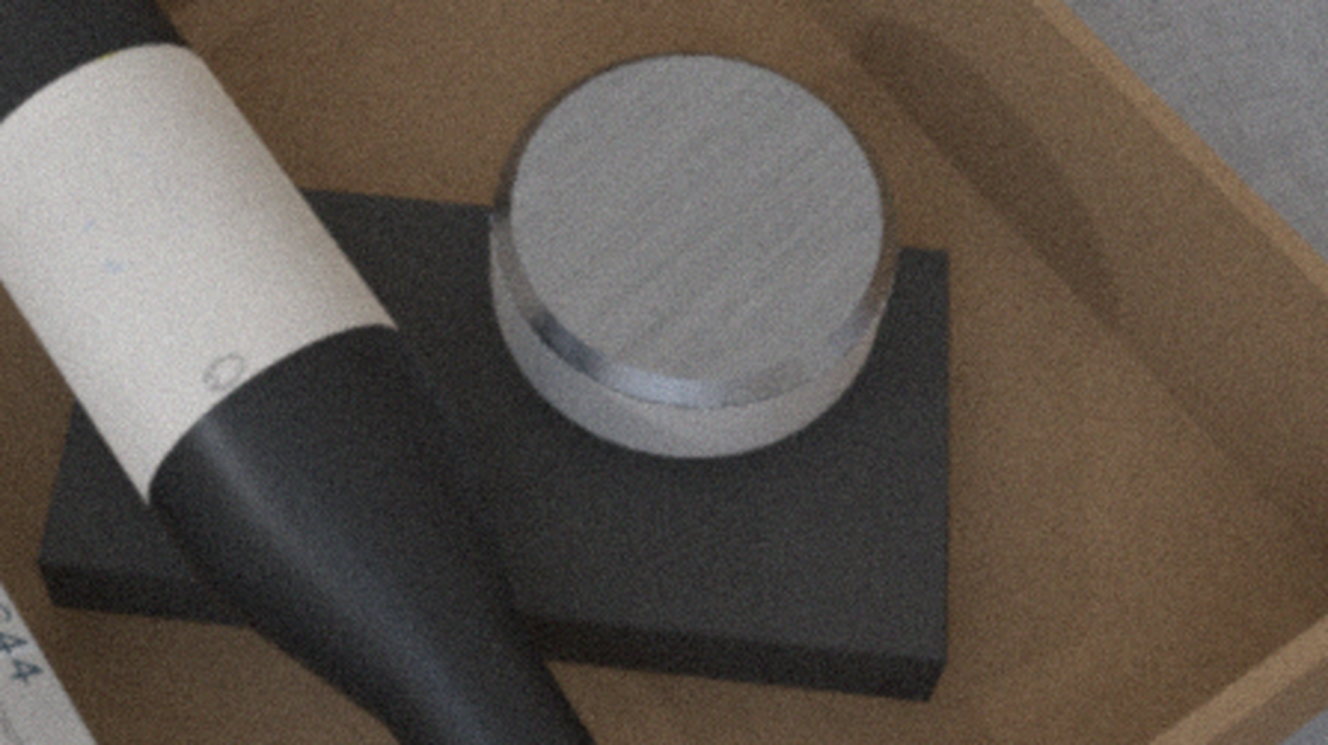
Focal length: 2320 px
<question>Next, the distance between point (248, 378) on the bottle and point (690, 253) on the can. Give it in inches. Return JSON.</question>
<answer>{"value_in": 3.9}</answer>
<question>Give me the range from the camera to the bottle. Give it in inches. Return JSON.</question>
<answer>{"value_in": 17.1}</answer>
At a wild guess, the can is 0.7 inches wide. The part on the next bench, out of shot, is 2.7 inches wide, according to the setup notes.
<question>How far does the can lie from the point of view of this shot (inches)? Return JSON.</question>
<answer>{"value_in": 18.8}</answer>
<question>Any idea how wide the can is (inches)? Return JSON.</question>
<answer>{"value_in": 3.3}</answer>
